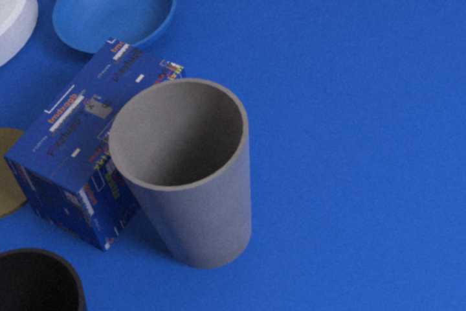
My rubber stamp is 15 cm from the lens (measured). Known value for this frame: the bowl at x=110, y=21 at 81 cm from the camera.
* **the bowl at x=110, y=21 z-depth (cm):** 81
